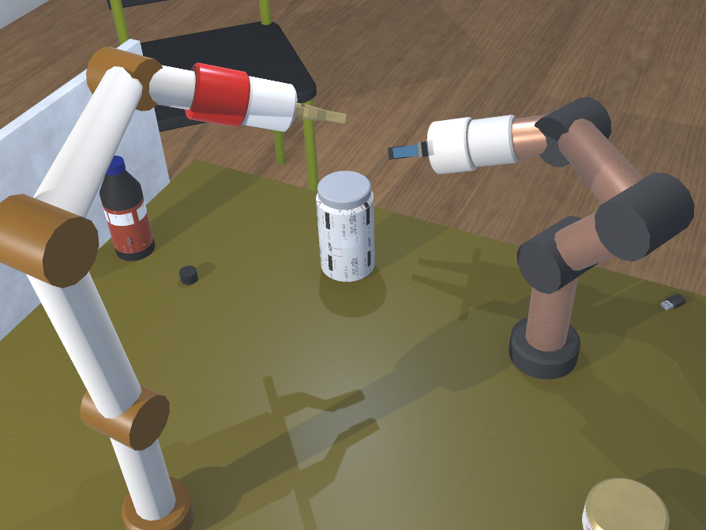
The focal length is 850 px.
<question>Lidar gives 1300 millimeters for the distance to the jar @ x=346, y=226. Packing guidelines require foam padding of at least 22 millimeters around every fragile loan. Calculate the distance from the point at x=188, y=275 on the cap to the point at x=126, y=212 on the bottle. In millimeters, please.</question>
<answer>141 millimeters</answer>
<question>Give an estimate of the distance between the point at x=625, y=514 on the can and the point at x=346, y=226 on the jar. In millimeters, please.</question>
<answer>565 millimeters</answer>
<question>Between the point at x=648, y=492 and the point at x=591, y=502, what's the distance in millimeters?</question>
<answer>Straight line: 73 millimeters.</answer>
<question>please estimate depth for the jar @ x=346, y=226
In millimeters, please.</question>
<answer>Depth: 1300 millimeters.</answer>
